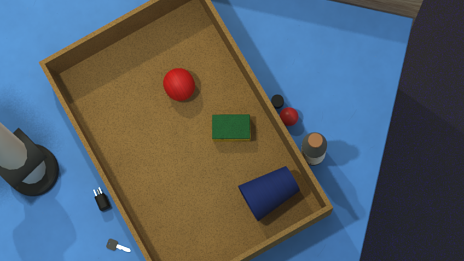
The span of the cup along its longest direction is 0.4 ft.
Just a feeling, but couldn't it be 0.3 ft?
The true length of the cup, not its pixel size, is 0.4 ft.
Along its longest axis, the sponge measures 0.3 ft.
